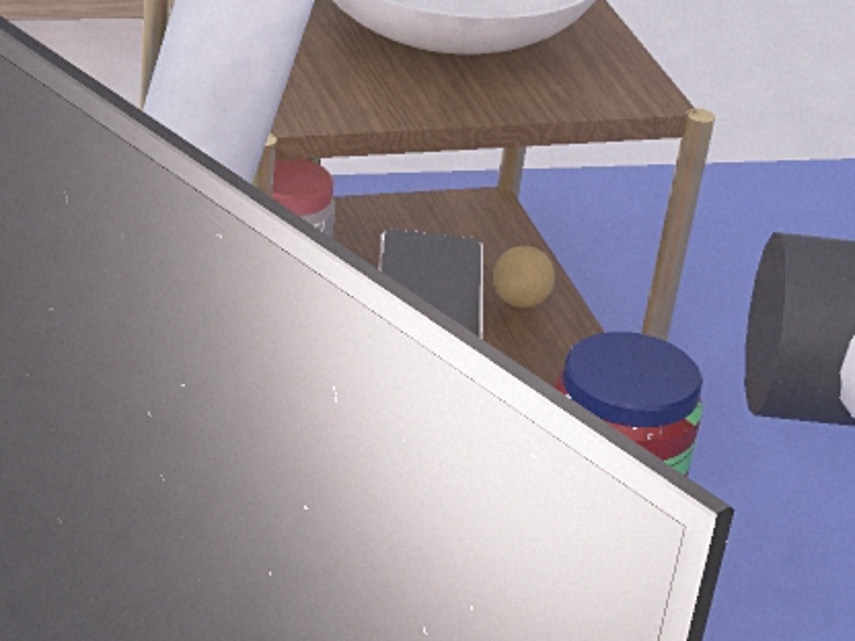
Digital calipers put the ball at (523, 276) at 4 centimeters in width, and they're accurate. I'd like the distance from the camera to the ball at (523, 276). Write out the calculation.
Actual span = 4.0 cm, as given
Opposite edges: (494, 277), (553, 277)
Apparent span = 553 − 494 = 59 px
Focal length ≈ 2270 px
Distance from the camera = focal length × actual span / apparent span = 2270 × 4.0 / 59 = 153.9 cm
